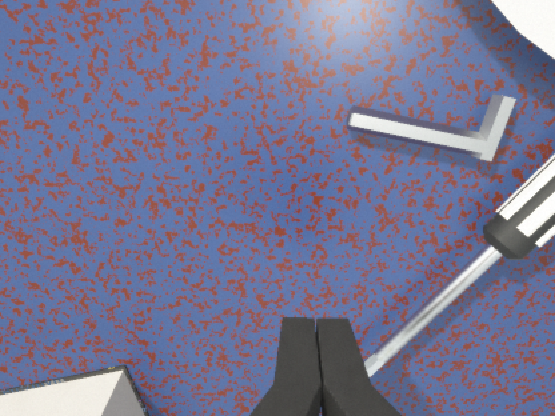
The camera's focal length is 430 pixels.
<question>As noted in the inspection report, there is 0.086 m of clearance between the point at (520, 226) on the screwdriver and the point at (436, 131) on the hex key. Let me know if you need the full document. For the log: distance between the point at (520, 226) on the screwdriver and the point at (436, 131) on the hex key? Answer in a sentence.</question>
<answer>I'll go with the given 0.086 m.</answer>
